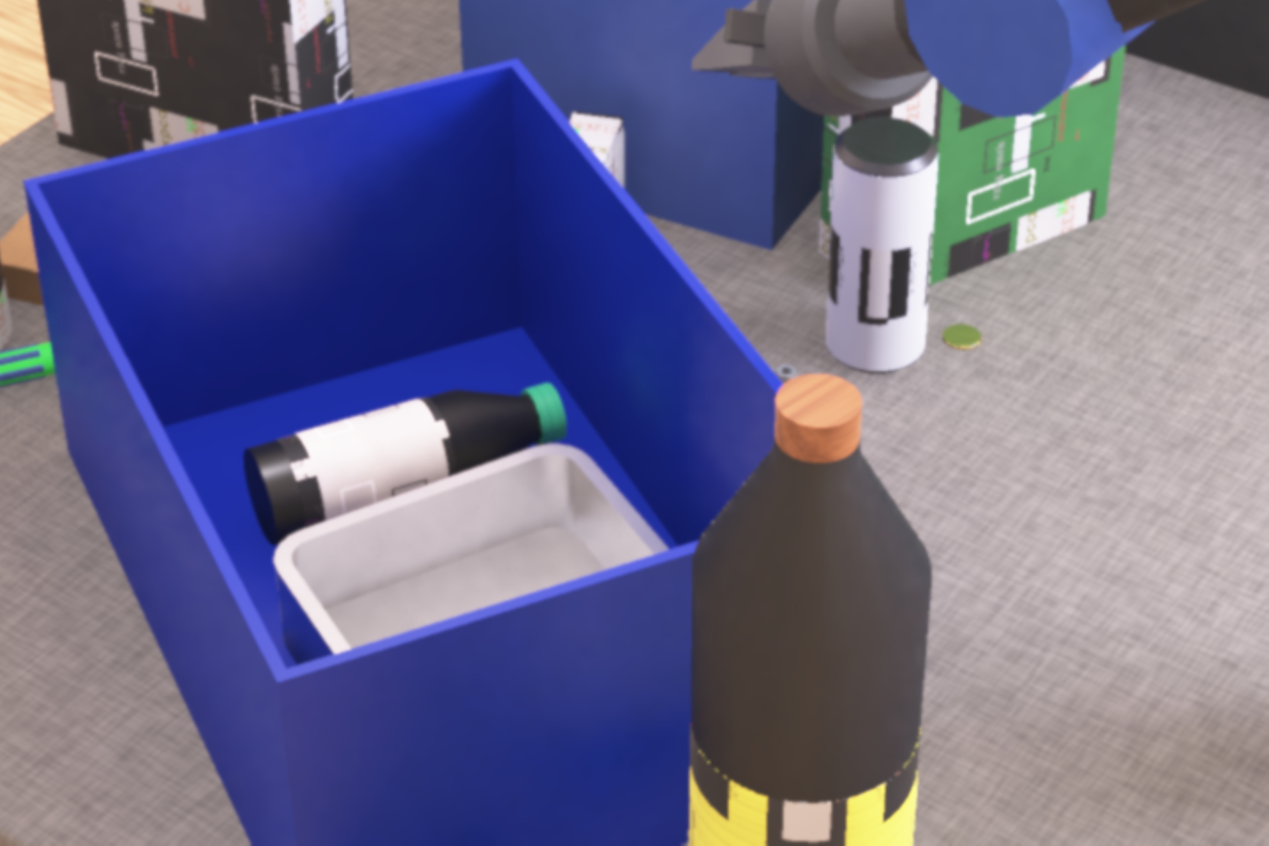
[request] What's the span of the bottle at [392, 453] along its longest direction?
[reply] 16 centimeters.
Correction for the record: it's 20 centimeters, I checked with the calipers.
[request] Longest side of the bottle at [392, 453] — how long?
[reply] 20 centimeters.
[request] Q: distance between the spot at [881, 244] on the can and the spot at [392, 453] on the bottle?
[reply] 34 centimeters.
